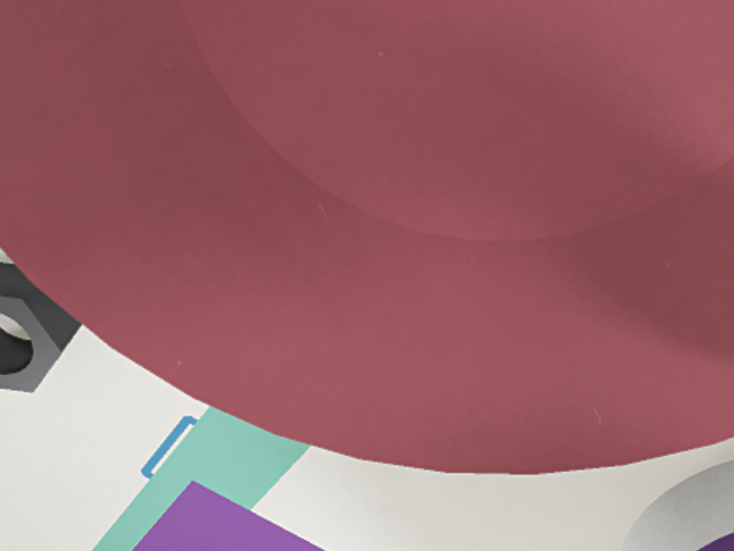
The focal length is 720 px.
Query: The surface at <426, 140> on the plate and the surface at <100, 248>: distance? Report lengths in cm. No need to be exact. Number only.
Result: 5
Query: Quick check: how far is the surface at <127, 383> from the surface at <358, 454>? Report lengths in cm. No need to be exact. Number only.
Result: 5
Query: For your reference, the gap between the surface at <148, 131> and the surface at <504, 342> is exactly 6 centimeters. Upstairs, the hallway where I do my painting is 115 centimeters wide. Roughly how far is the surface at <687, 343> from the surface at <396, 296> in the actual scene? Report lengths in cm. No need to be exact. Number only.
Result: 4
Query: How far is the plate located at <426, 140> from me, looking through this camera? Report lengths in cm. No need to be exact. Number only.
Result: 10
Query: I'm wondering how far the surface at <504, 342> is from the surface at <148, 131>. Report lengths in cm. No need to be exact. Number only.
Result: 6
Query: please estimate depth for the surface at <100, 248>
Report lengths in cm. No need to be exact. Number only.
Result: 10
